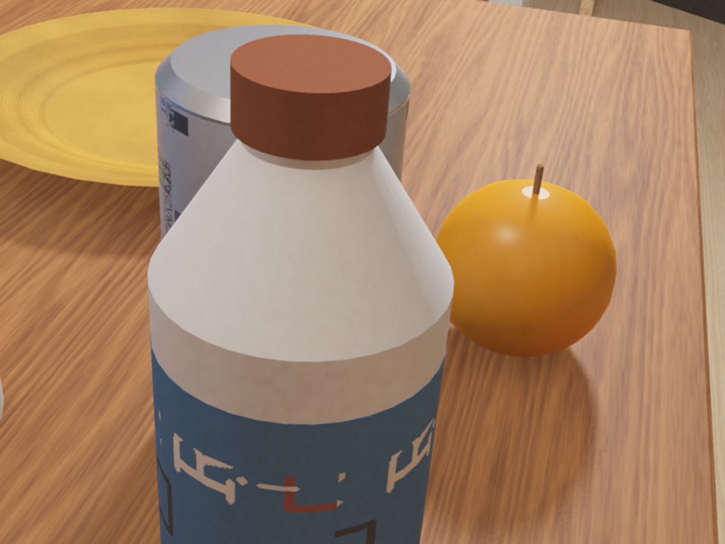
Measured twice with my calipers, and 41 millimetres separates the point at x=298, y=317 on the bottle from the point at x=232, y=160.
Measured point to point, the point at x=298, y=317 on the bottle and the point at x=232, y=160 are 41 millimetres apart.
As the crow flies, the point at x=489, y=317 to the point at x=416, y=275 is 181 millimetres.
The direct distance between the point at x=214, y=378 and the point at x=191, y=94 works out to 101 millimetres.
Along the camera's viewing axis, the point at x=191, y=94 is 306 millimetres out.
